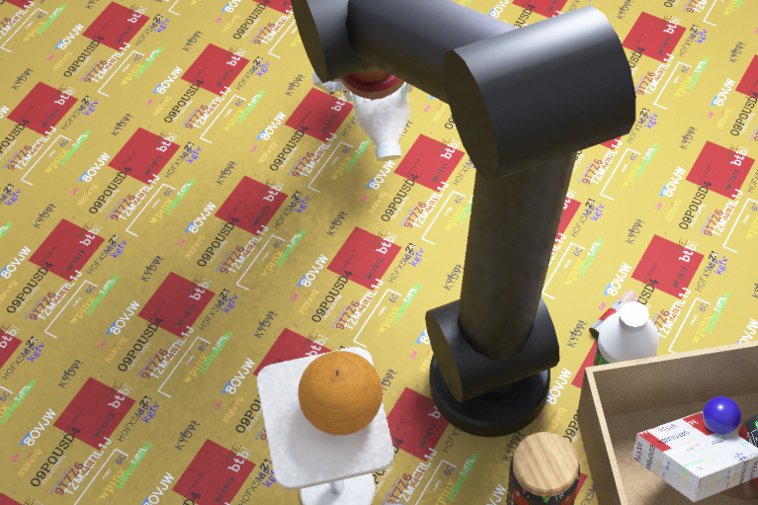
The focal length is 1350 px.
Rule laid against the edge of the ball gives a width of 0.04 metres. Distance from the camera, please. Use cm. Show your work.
Physical size = 4.0 cm (given)
Edge pixels: (703, 415), (740, 415)
Size in the image = 740 - 703 = 37 px
Distance = focal length * physical size / size in the image = 1350 * 4.0 / 37 = 145.9 cm
